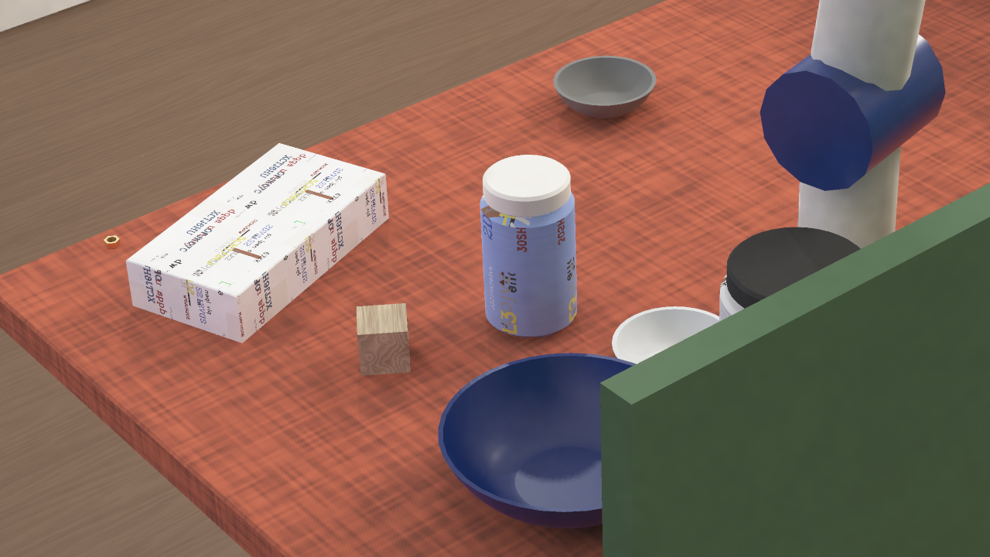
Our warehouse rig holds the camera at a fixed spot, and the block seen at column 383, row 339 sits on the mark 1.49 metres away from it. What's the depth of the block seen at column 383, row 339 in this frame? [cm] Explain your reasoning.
Depth ≈ 149.0 cm (as stated)
So the depth is 149.0 cm.
